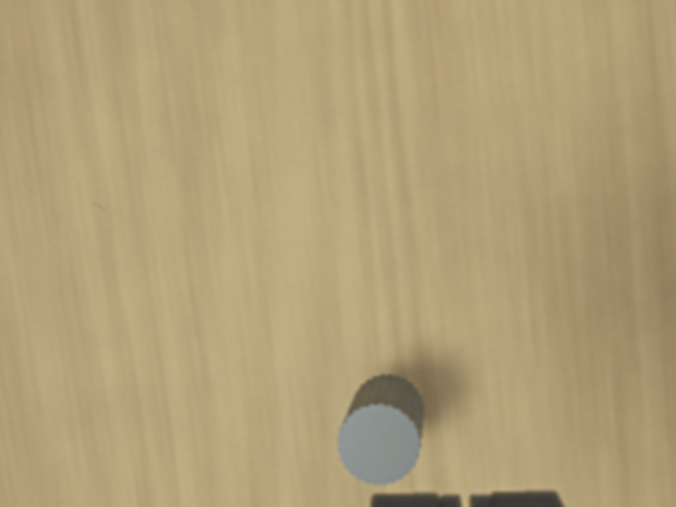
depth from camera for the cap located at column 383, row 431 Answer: Estimated at 17 centimeters.
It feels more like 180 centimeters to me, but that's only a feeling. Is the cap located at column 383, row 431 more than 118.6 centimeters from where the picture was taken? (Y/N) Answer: N
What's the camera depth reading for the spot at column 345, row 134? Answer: Approximately 19.3 centimeters.
